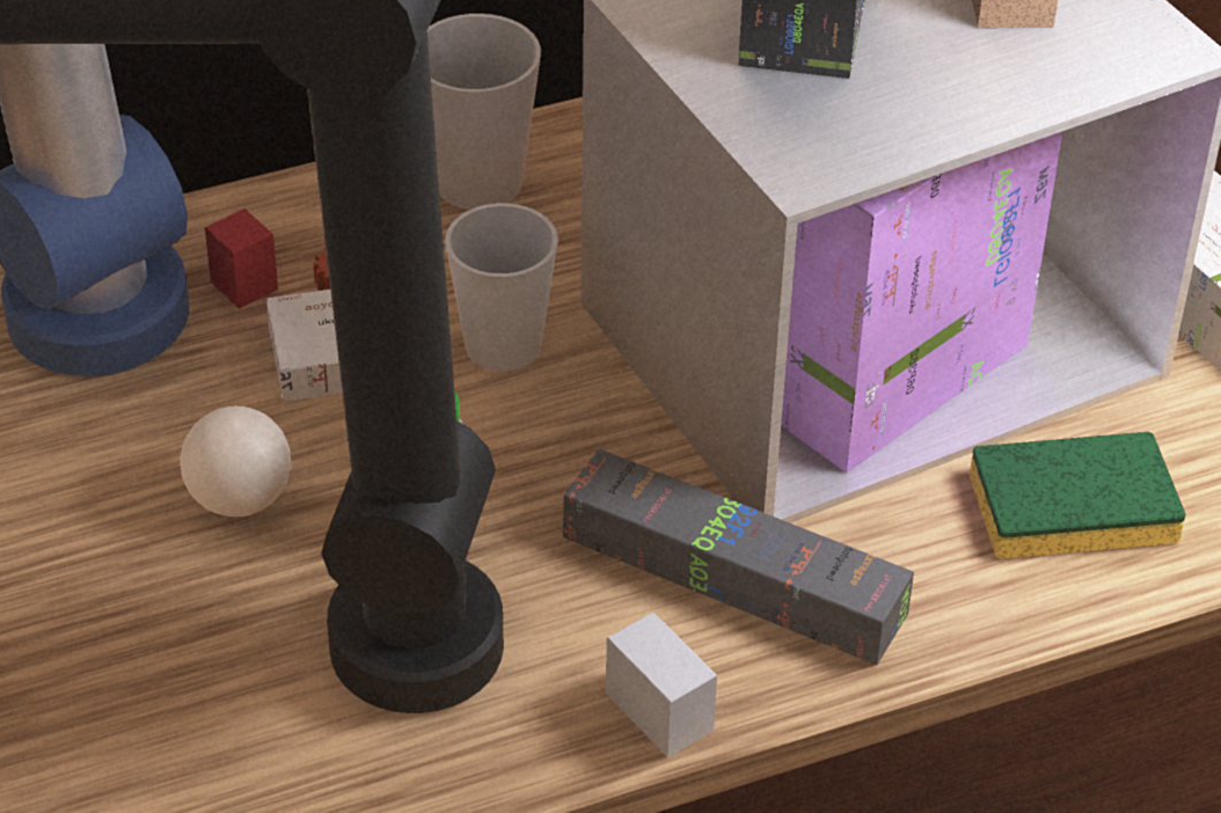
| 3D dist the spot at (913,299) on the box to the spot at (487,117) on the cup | 0.34 m. |
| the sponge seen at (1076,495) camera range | 1.6 m. |
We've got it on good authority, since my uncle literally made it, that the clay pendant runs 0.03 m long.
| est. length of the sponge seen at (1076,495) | 0.12 m. |
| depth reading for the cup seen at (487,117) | 1.78 m. |
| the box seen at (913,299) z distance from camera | 1.59 m. |
